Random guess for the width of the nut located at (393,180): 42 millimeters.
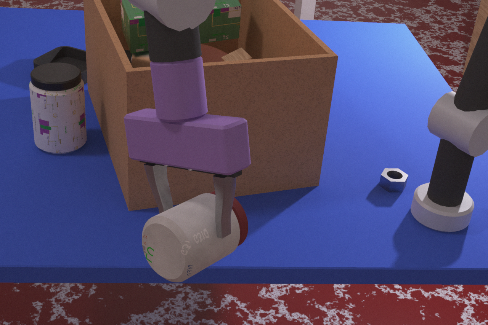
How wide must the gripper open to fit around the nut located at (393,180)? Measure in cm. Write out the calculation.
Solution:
Depth ≈ 112.3 cm
Opposite edges: (380, 177), (406, 183)
Span in the image = √((406 - 380)² + (183 - 177)²) = 27 px
Focal length ≈ 720 px
Real span = depth · span in the image / focal length = 112.3 · 27 / 720 = 4.2 cm
